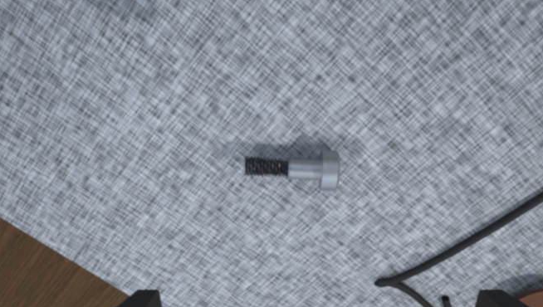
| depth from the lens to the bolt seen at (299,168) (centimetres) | 24.1 |
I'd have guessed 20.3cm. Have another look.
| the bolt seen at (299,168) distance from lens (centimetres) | 24.1 |
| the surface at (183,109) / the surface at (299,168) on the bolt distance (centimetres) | 9.6 |
